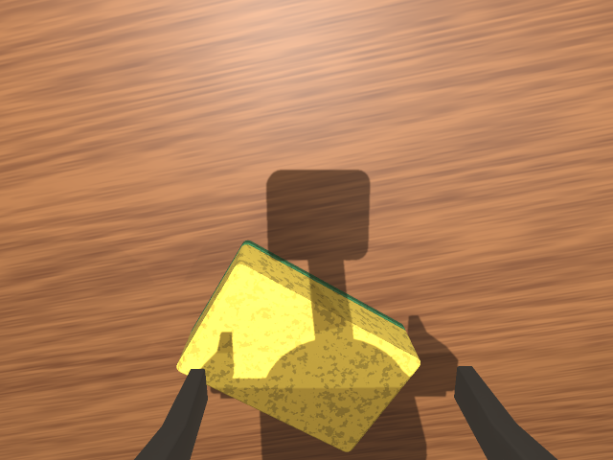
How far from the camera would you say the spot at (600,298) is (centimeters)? Approximately 25 cm
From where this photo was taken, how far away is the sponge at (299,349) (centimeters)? Approximately 21 cm
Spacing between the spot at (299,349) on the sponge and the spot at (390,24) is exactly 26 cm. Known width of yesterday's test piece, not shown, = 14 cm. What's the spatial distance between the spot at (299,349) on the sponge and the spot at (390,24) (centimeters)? 26 cm
